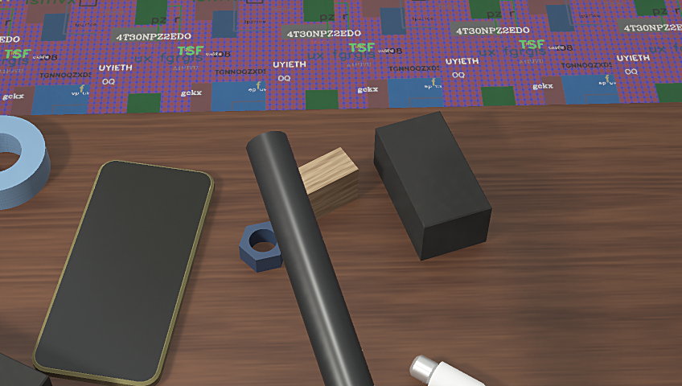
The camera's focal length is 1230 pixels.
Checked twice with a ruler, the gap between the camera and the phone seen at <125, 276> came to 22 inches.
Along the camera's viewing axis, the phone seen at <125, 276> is 22 inches out.
